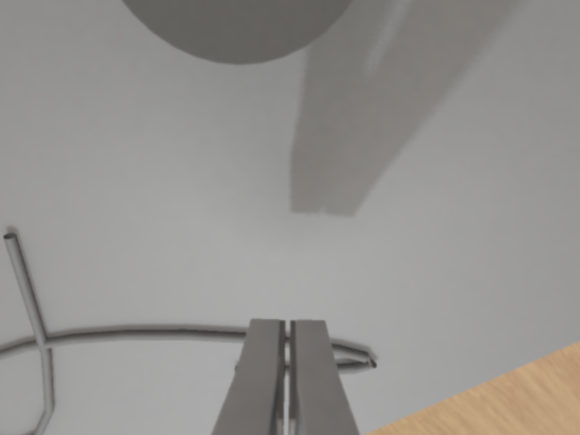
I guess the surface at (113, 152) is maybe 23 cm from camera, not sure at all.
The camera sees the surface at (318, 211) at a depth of 14.6 cm.
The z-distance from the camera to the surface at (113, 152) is 13.9 cm.
